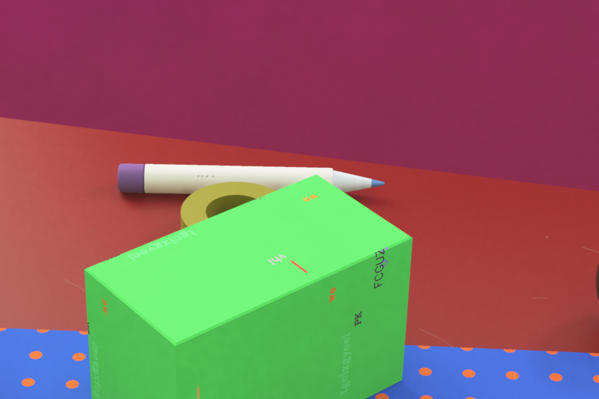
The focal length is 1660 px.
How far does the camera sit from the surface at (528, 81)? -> It's 115.9 centimeters away.
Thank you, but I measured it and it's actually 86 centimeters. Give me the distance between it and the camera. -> The camera is 86 centimeters from the surface at (528, 81).
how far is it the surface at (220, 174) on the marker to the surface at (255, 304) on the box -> 16.9 centimeters
